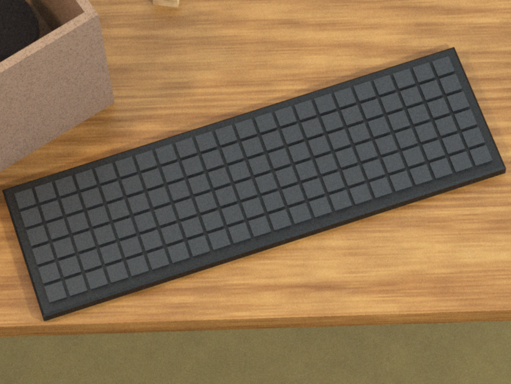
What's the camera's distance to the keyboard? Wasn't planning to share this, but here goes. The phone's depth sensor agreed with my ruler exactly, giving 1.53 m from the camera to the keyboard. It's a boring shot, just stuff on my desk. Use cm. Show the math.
Depth ≈ 153.0 cm, as given
Answer: 153.0 cm
